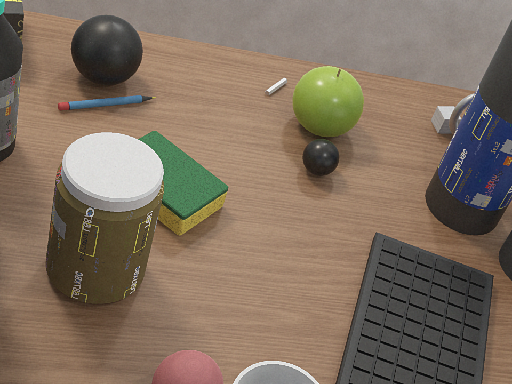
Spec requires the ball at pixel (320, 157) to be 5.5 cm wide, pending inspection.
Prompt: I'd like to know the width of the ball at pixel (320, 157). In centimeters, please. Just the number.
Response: 3.9

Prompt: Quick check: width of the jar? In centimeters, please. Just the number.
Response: 8.3

